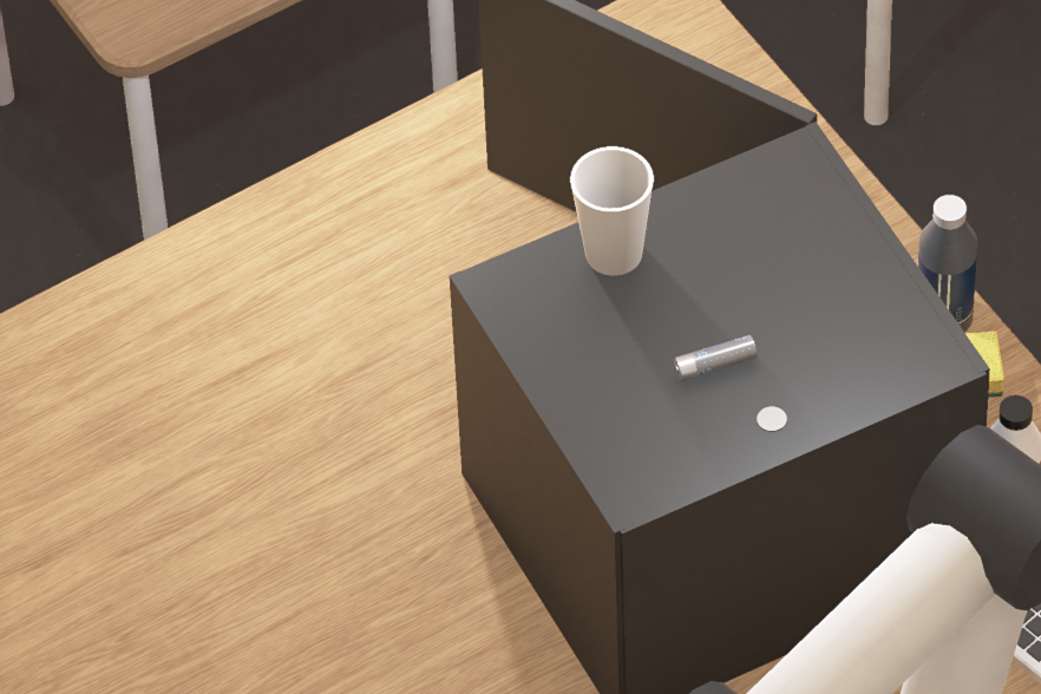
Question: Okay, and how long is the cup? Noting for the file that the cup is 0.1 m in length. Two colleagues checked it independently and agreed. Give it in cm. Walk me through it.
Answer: Real span ≈ 10.0 cm (your figure)
No estimate is needed, so the answer is 10.0 cm.
